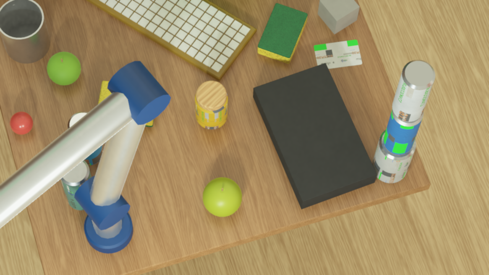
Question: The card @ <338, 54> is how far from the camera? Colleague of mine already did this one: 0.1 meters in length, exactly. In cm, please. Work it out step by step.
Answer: True size = 10.0 cm (as stated)
Endpoints: (316, 57), (359, 51)
Size in pixels = sqrt((359 - 316)^2 + (57 - 51)^2) = 43 px
Focal length ≈ 1290 px
Distance = focal length * true size / size in pixels = 1290 * 10.0 / 43 = 300.0 cm
